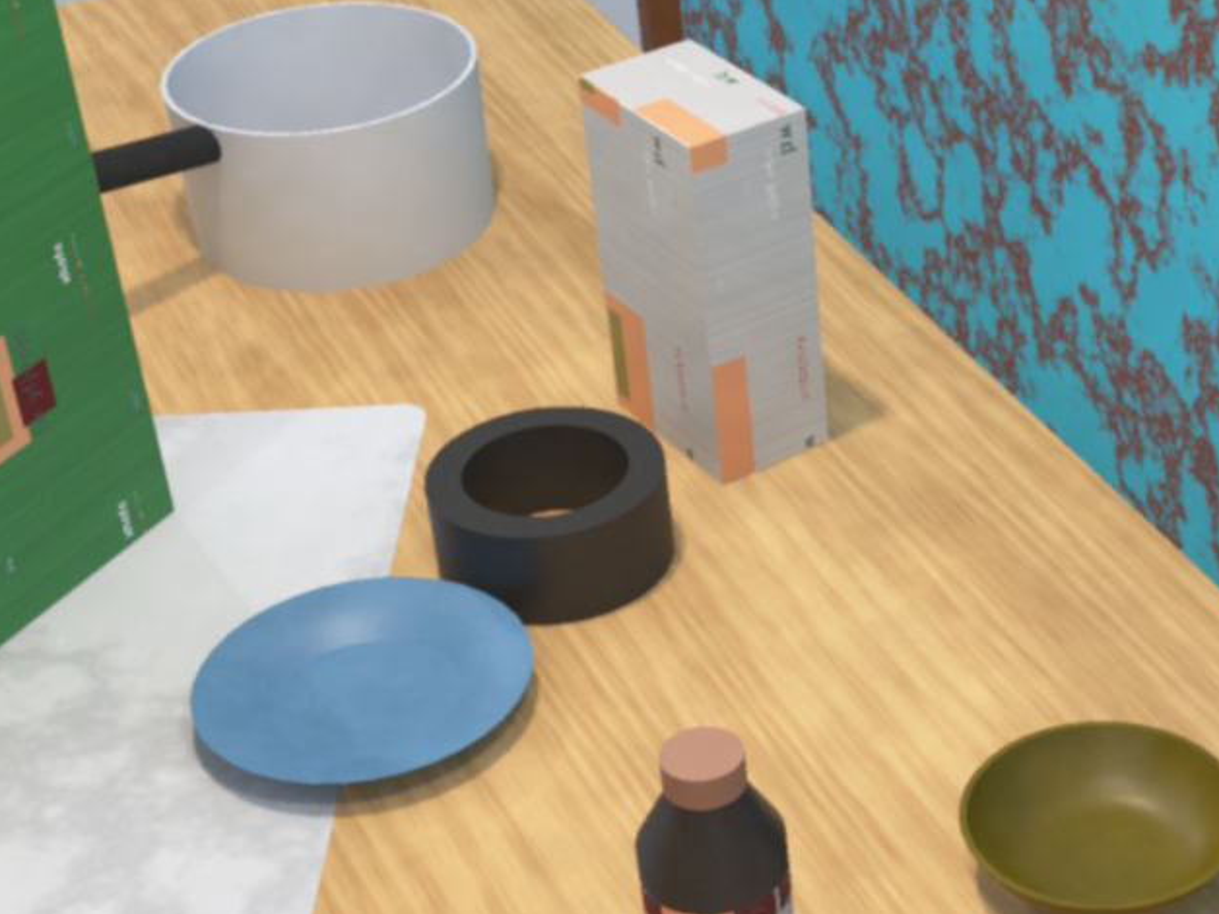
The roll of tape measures 0.104 m across.
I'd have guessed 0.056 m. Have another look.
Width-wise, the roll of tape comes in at 0.104 m.
